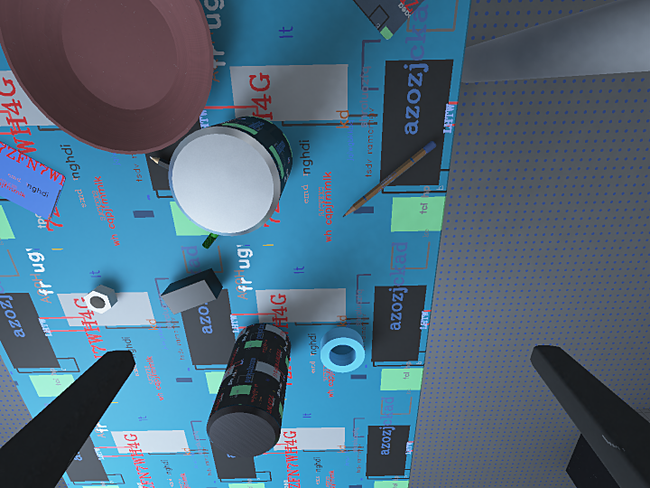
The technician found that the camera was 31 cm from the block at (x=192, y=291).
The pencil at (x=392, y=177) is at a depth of 28.6 cm.
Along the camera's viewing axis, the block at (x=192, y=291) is 31 cm out.
